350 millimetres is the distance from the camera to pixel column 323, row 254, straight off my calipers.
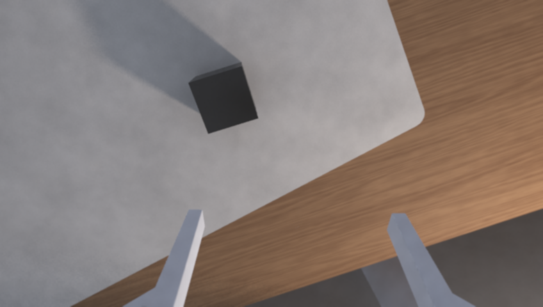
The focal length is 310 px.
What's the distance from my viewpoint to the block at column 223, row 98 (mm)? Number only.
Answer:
233
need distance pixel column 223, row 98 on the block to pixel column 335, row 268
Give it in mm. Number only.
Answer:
244
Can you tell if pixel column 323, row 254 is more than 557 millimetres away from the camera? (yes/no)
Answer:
no
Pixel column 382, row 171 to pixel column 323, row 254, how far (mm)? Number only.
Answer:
117
